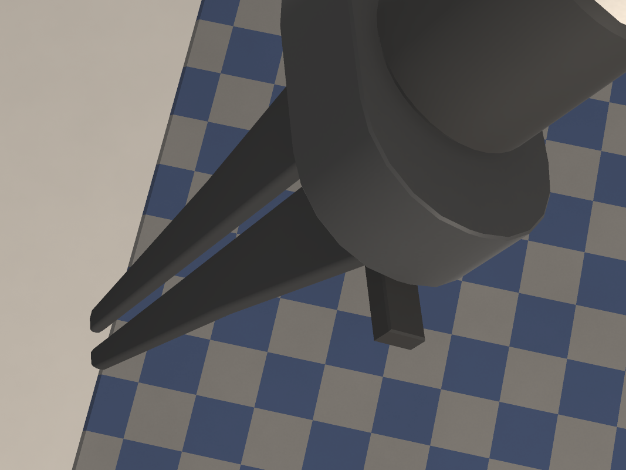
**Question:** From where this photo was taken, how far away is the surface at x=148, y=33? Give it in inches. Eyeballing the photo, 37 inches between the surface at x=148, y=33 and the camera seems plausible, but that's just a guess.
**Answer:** The distance between the lens and the surface at x=148, y=33 is 65.3 inches.

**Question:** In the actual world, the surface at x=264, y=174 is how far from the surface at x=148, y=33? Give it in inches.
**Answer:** As the crow flies, the surface at x=264, y=174 to the surface at x=148, y=33 is 49.6 inches.

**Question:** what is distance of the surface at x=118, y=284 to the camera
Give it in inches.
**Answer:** The camera is separated from the surface at x=118, y=284 by 18.5 inches.

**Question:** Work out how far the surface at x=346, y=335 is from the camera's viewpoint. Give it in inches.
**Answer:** Measured from the camera, the surface at x=346, y=335 is 31.1 inches away.

